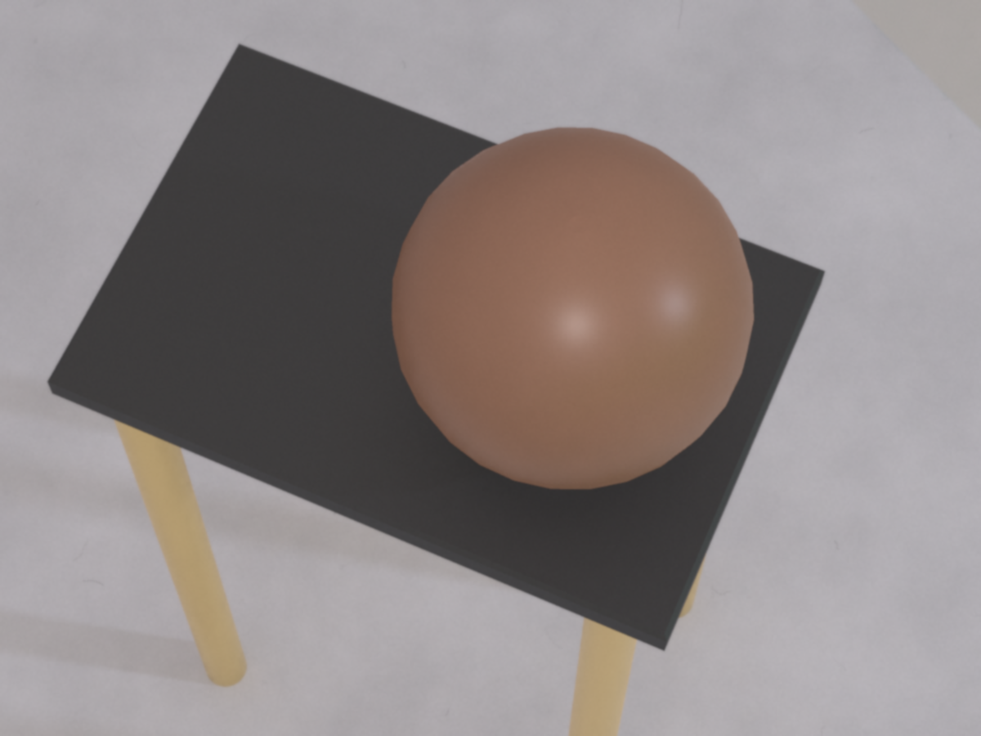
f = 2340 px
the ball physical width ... 65 mm
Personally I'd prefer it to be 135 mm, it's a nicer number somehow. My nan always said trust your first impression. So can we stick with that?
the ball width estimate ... 65 mm
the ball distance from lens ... 400 mm
